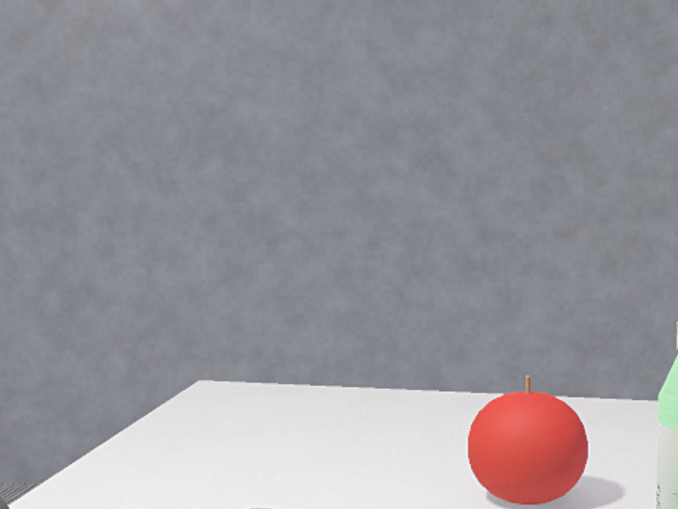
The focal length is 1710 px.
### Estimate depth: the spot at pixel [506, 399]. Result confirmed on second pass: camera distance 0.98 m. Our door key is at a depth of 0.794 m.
0.98 m

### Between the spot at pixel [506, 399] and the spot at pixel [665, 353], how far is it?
3.433 m

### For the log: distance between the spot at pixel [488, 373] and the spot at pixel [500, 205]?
0.421 m

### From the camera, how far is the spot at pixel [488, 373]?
4.289 m

